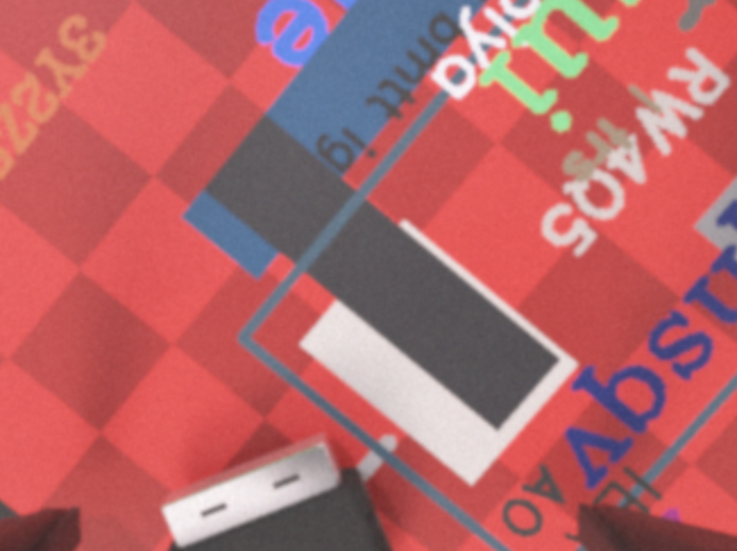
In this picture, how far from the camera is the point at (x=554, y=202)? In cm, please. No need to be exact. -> ~14 cm
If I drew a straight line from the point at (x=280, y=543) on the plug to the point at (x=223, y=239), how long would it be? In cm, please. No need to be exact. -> ~5 cm
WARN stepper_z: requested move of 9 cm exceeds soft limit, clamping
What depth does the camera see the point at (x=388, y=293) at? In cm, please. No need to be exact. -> ~14 cm
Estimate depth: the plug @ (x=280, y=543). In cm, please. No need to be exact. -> ~14 cm
